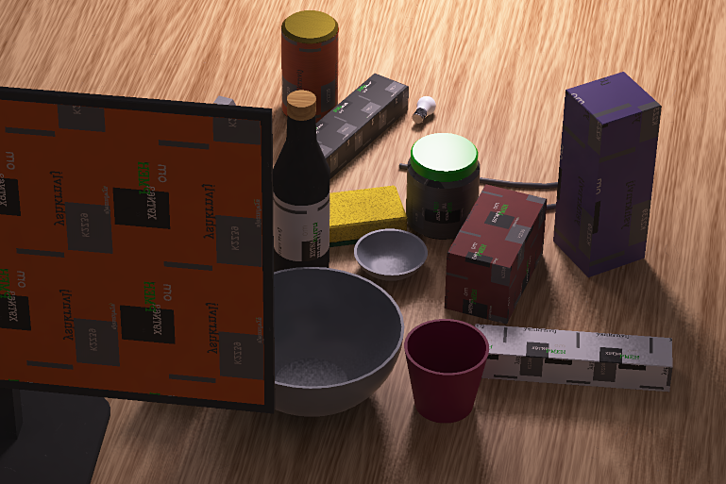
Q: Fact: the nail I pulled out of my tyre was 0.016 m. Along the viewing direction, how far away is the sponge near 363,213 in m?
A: It's 2.64 m away.
